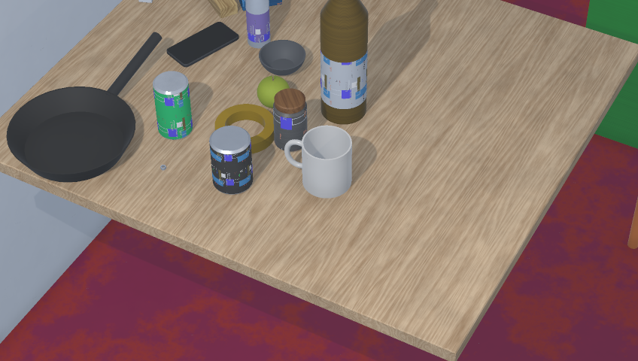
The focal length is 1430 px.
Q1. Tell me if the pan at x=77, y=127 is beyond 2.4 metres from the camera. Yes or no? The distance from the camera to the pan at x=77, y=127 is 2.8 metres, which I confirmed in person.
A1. Yes.

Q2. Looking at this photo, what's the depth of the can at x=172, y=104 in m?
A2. 2.71 metres.

